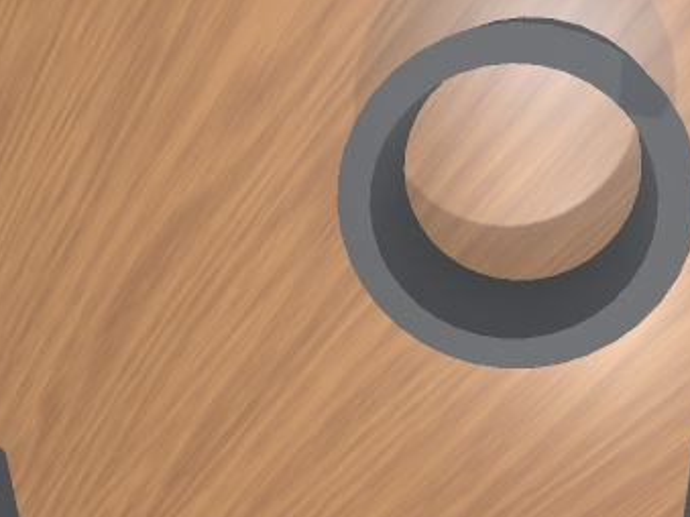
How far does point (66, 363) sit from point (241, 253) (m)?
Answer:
0.1 metres
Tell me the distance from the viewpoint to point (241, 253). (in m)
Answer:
0.28 metres
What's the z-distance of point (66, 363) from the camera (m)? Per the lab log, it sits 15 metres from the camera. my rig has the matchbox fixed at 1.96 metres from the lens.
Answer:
I think there's been a mix-up: it looks like 0.32 metres, not 15 metres.
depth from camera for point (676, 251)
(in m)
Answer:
0.19 metres
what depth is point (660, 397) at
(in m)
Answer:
0.25 metres
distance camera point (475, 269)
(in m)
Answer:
0.25 metres
